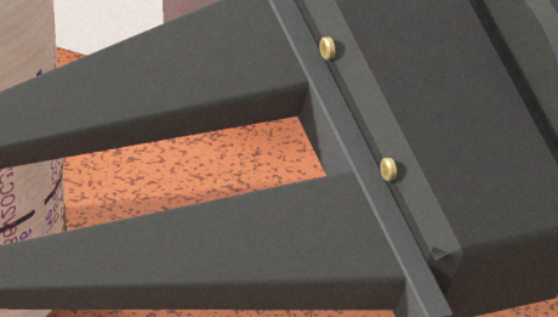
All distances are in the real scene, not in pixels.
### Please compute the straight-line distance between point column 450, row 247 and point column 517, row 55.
Approximately 57 mm.

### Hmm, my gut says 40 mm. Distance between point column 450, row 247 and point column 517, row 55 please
Approximately 57 mm.

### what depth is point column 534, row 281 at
Approximately 665 mm.

